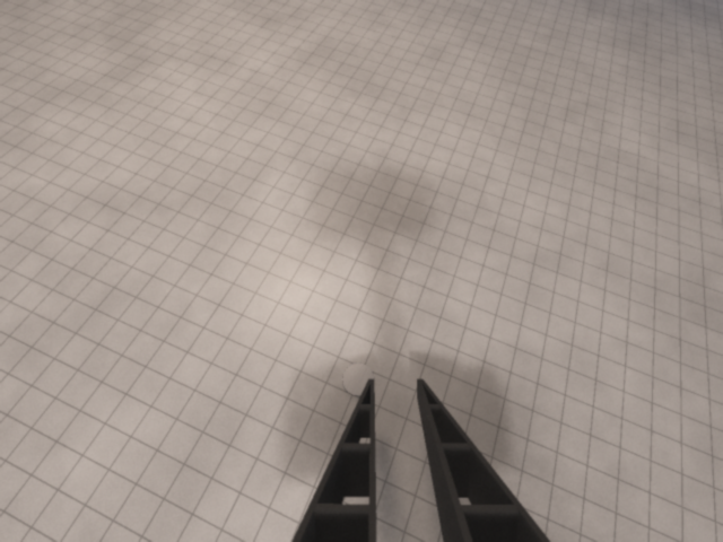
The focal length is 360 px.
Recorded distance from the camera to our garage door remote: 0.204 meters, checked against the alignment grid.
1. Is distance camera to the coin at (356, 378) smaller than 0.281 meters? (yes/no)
yes
